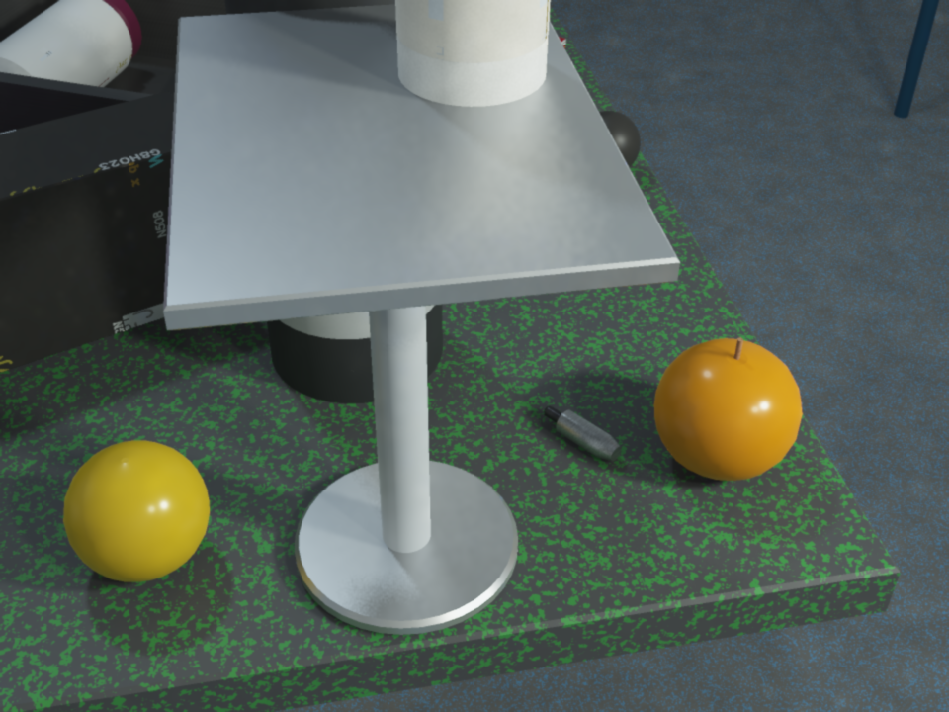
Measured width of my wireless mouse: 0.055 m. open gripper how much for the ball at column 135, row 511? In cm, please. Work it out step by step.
Depth ≈ 46.2 cm
Edge pixels: (84, 563), (188, 459)
Size in the image = √((188 − 84)² + (563 − 459)²) = 147 px
Focal length ≈ 1170 px
True size = depth × size in the image / focal length = 46.2 × 147 / 1170 = 5.8 cm
